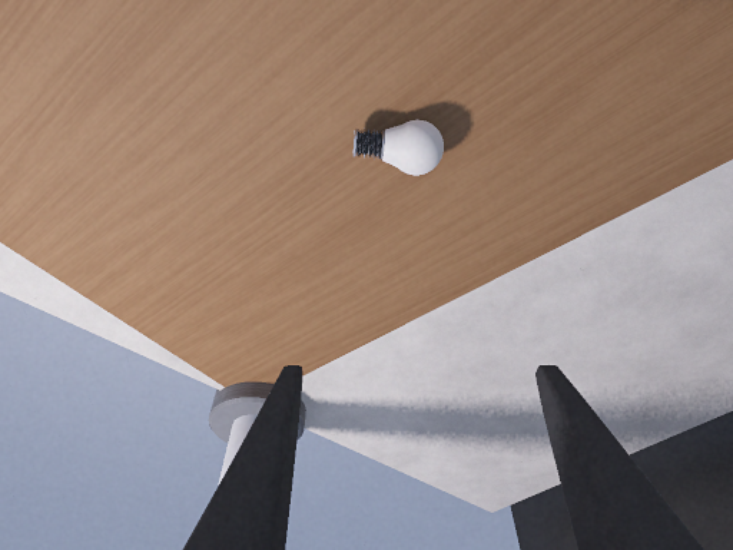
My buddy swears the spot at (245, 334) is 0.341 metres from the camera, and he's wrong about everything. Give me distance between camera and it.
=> 0.399 metres
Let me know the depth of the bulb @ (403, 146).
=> 0.263 metres
